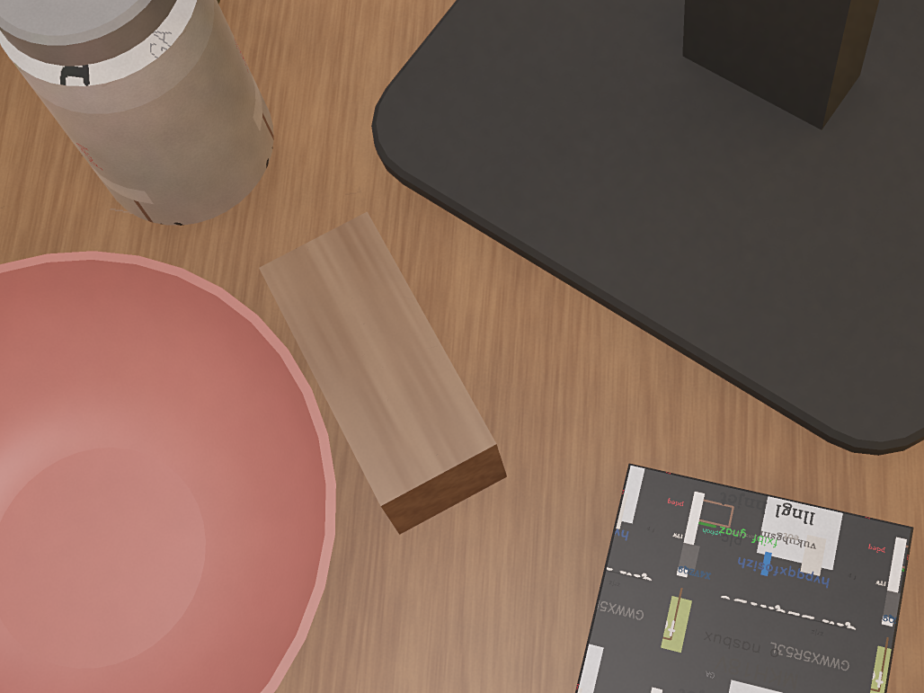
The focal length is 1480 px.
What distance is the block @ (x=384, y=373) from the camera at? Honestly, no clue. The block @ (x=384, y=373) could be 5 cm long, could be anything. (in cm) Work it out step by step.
Real size ≈ 9.6 cm
Edge pixels: (314, 239), (454, 505)
Size in pixels = √((454 - 314)² + (505 - 239)²) = 301 px
Distance = focal length · real size / size in pixels = 1480 · 9.6 / 301 = 47.2 cm
